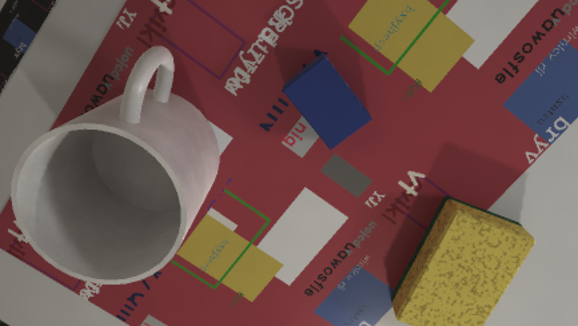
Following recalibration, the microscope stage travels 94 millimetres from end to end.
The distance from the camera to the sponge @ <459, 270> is 324 millimetres.
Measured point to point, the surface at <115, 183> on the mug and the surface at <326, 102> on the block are 163 millimetres apart.
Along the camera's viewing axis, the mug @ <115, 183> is 339 millimetres out.
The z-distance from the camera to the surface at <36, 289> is 377 millimetres.
